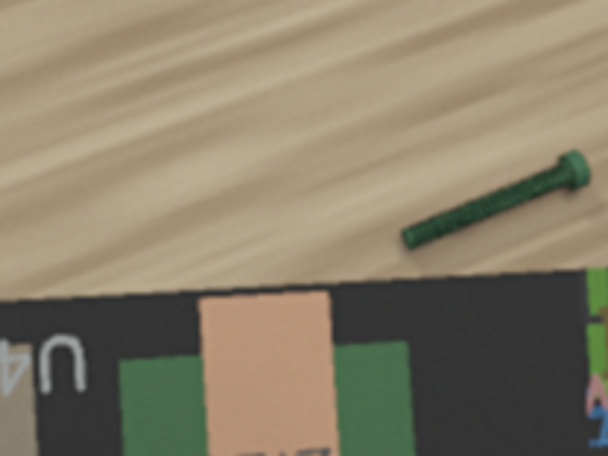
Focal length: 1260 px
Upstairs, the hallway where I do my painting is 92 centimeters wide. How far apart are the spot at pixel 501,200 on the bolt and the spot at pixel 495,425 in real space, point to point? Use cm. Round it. 3 centimeters.
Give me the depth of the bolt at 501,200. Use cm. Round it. 19 centimeters.
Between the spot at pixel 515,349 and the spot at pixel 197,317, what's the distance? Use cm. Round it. 5 centimeters.
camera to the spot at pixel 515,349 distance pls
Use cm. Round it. 18 centimeters.
